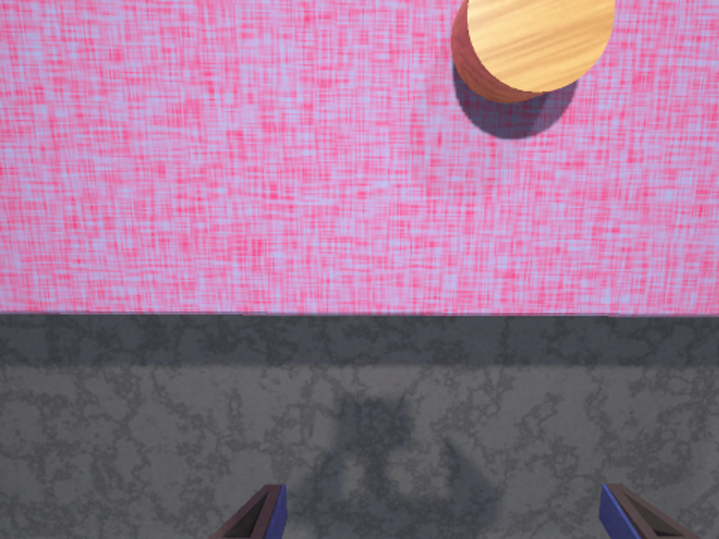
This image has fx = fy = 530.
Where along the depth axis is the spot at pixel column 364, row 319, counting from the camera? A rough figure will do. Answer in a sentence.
I'd estimate 0.89 m.
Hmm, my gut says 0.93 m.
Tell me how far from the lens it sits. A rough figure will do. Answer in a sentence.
That's 0.89 m.
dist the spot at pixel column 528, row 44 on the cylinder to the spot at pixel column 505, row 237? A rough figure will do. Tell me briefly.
Roughly 0.08 m.
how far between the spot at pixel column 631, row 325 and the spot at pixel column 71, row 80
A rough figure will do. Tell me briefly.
About 0.89 m, straight-line.
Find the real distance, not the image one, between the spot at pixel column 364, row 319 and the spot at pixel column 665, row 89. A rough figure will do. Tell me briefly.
Estimated: 0.71 m.
